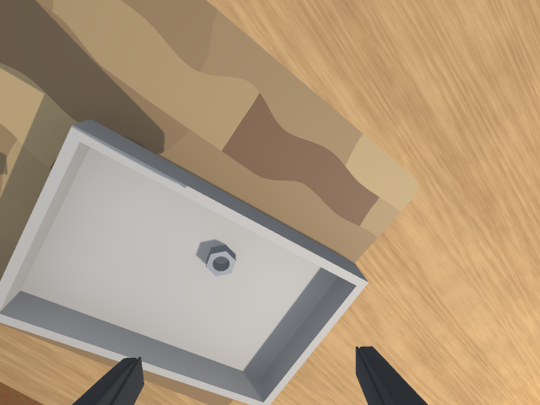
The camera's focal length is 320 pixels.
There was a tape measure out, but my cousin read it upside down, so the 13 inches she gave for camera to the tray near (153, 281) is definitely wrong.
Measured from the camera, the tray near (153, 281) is 10 inches away.
